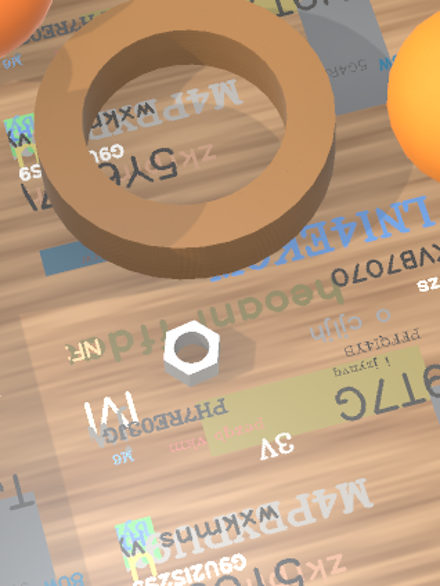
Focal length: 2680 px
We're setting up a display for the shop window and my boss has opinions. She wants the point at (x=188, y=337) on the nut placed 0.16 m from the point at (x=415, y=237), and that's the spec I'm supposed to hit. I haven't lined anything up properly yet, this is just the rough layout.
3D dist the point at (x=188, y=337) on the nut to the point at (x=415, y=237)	0.094 m
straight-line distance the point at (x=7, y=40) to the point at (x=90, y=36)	0.032 m
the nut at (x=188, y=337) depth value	0.969 m
